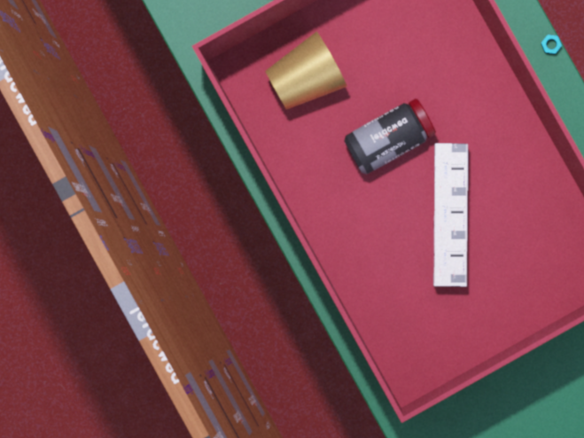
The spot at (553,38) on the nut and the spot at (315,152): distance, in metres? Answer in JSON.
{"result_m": 0.39}
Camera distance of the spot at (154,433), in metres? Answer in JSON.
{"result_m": 3.54}
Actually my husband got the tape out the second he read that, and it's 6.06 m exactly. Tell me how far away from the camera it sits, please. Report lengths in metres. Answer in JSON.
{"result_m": 6.06}
